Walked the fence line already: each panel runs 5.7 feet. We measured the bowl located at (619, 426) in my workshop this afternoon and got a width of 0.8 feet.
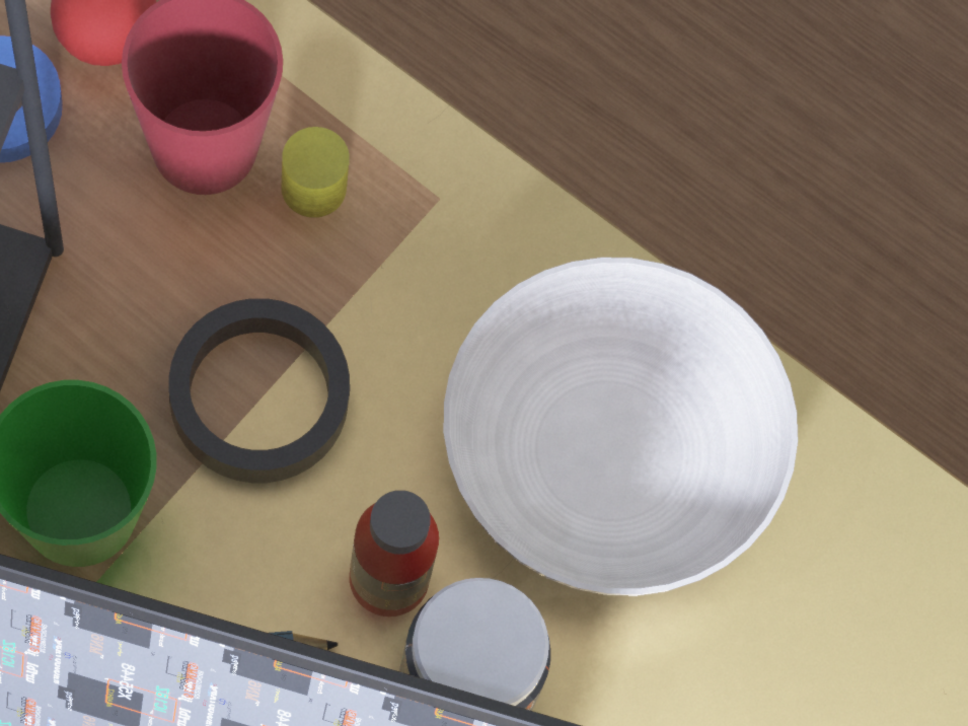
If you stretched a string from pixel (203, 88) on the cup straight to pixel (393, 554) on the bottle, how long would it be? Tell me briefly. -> I get 1.4 feet.
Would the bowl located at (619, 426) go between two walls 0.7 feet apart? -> No.
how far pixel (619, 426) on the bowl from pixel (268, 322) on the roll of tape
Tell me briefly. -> Straight line: 0.9 feet.
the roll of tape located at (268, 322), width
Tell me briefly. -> 0.4 feet
